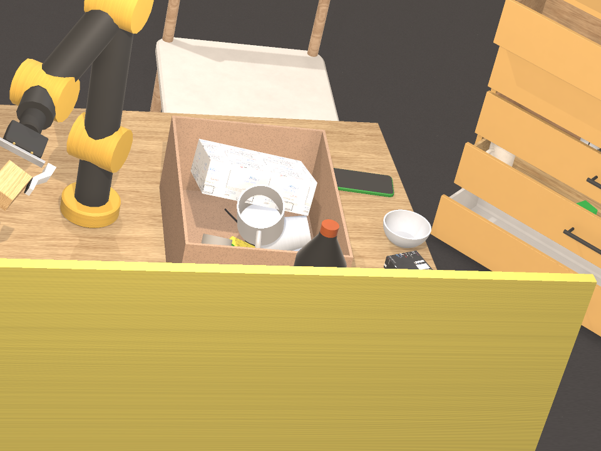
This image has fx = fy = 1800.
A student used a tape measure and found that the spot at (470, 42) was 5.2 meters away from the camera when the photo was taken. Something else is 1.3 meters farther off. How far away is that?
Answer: Going by the figure you gave, it's 6.5 meters.
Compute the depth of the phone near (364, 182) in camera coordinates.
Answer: 3.27 meters.
